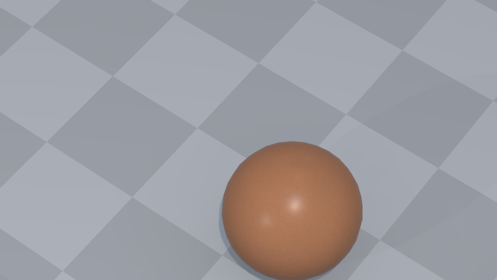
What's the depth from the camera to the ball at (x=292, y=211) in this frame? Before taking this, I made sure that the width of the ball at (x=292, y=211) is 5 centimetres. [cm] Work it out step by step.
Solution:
Real size ≈ 5.0 cm (given)
Edges: (242, 260), (341, 161)
Apparent size = √((341 - 242)² + (260 - 161)²) = 140 px
Focal length ≈ 1450 px
Distance from the camera = focal length · real size / apparent size = 1450 · 5.0 / 140 = 51.8 cm
